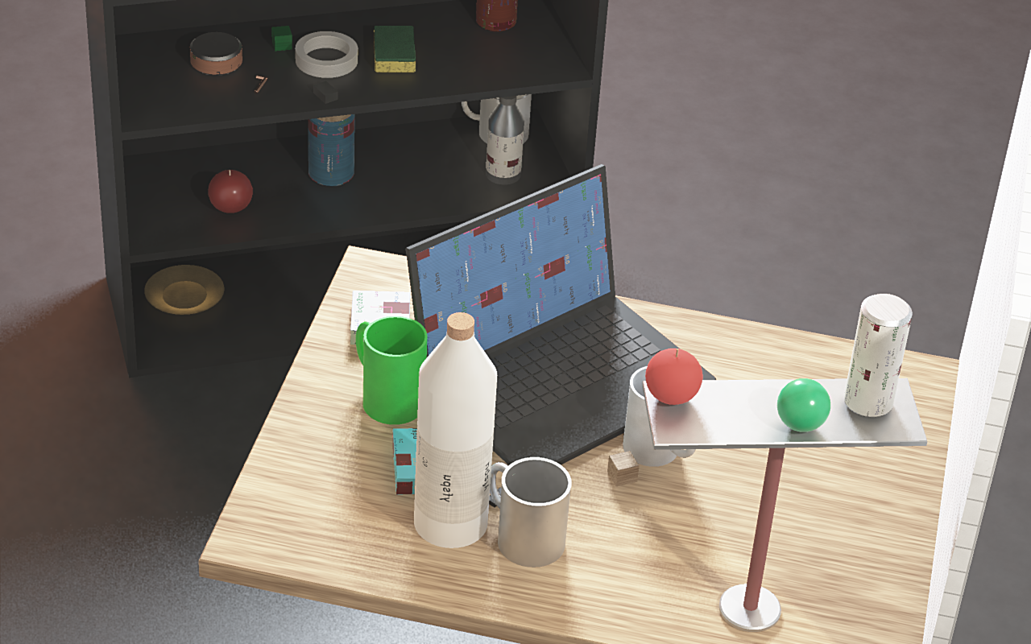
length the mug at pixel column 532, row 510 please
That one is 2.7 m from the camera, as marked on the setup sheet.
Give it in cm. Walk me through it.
Depth = 270.0 cm, as given
Endpoints: (530, 458), (530, 567)
Apparent size = 567 - 458 = 109 px
Focal length ≈ 2330 px
Physical size = depth · apparent size / focal length = 270.0 · 109 / 2330 = 12.6 cm
